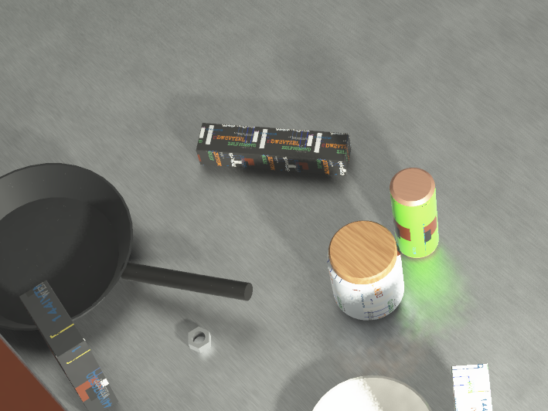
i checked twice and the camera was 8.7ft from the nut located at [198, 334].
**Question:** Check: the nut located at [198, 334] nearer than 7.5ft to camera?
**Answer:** no

